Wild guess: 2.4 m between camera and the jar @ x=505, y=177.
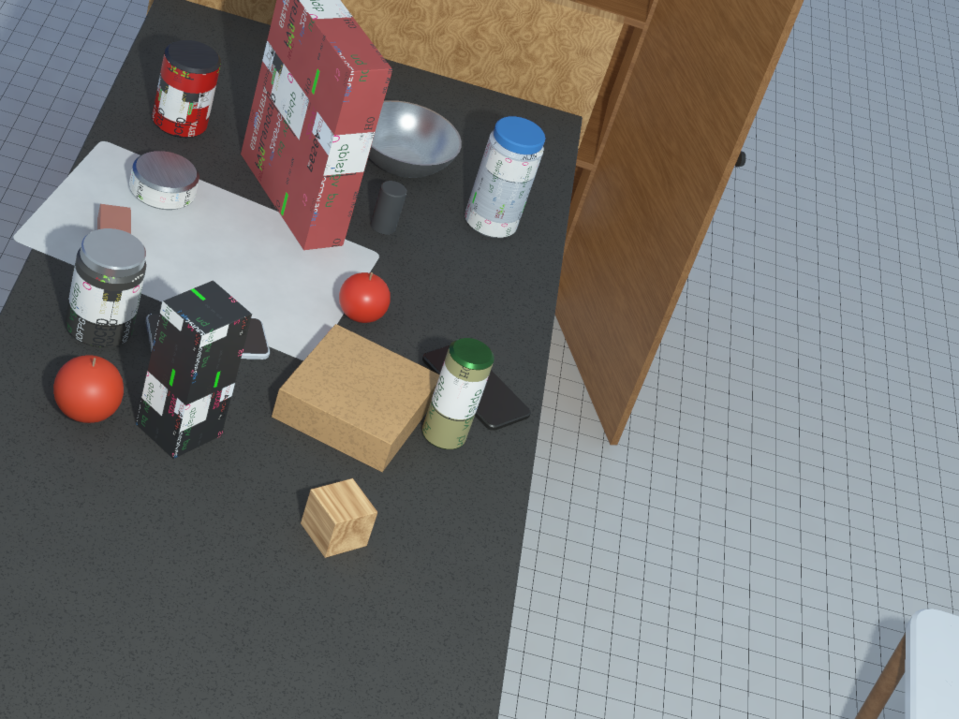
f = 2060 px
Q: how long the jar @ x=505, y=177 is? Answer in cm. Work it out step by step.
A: Distance ≈ 270.7 cm
Endpoints: (486, 235), (524, 119)
Apparent size = sqrt((524 - 486)^2 + (235 - 119)^2) = 122 px
Physical size = distance * apparent size / focal length = 270.7 * 122 / 2060 = 16.0 cm
